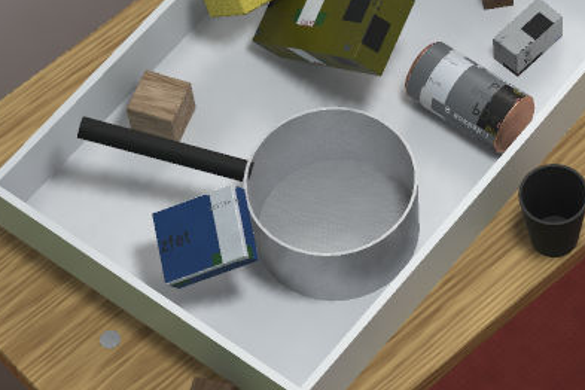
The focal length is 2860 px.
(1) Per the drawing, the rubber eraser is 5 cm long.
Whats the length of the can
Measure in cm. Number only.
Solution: 13
